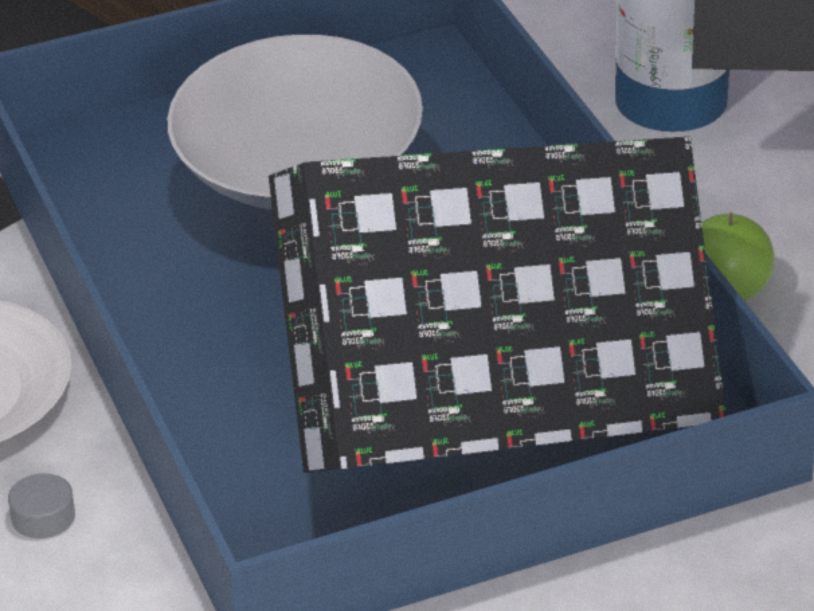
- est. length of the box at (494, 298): 0.29 m
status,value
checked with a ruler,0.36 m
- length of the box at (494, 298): 0.36 m
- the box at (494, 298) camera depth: 2.15 m
